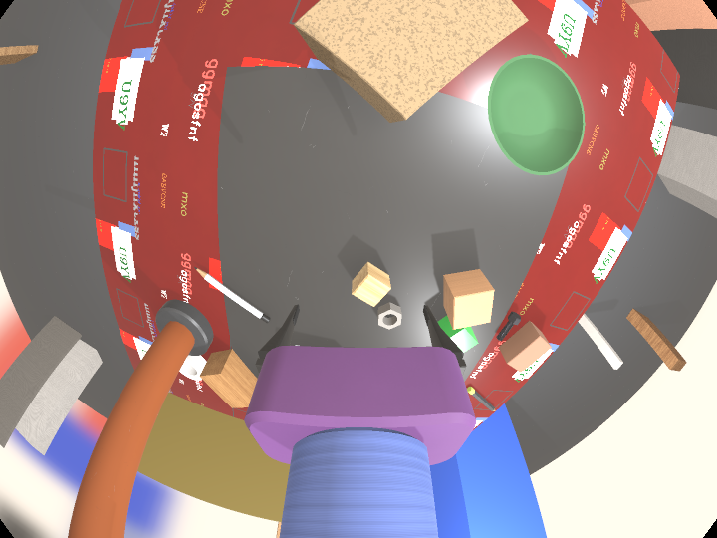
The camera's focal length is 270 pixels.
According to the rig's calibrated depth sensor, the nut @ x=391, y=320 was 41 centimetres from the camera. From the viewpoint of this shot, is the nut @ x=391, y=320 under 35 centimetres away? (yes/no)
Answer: No
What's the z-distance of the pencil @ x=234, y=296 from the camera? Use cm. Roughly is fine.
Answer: 39 centimetres
